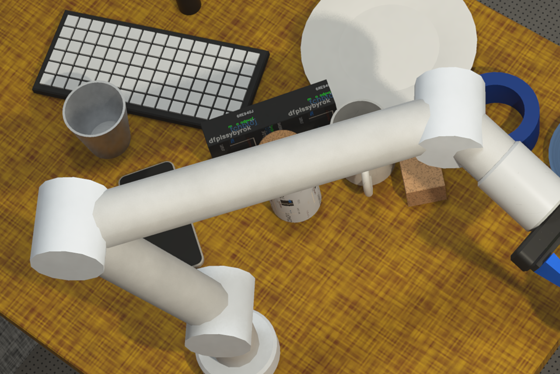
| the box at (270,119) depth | 2.1 metres |
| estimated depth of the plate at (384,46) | 2.2 metres |
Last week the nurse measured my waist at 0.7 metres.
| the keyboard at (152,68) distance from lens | 2.2 metres |
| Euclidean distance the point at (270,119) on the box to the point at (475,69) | 0.3 metres |
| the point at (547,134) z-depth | 2.1 metres |
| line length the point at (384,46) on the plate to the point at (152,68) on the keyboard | 0.3 metres |
